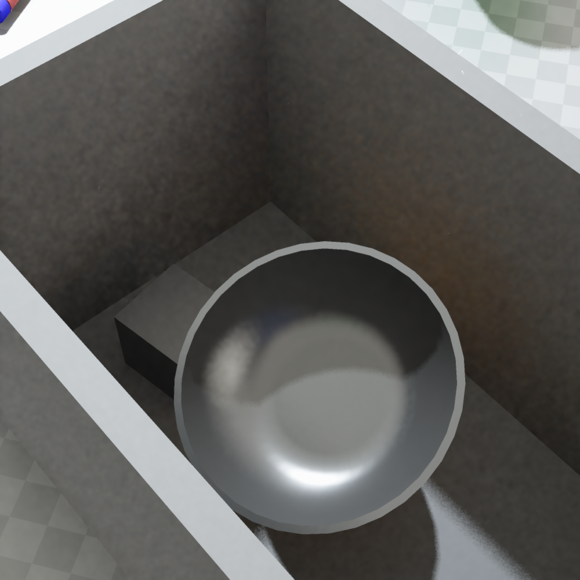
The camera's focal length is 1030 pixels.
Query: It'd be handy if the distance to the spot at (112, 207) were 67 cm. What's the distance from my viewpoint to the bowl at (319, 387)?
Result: Roughly 41.8 cm
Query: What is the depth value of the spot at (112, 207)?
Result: Roughly 48.6 cm
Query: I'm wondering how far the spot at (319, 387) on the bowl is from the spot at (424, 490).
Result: Roughly 9.3 cm
